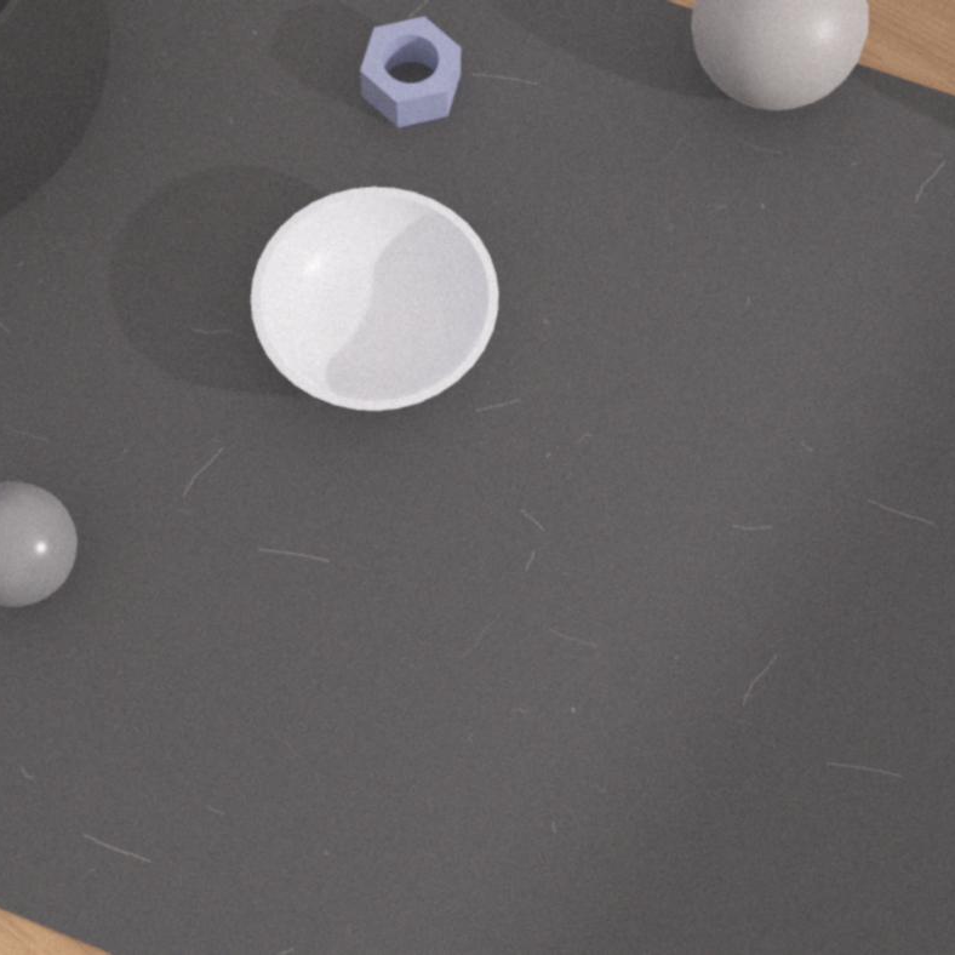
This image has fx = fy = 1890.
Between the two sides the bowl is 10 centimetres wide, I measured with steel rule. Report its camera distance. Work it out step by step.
Actual size = 10.0 cm, as given
Edge pixels: (292, 380), (457, 216)
Size in the image = sqrt((457 - 292)^2 + (380 - 216)^2) = 233 px
Distance = focal length * actual size / size in the image = 1890 * 10.0 / 233 = 81.1 cm
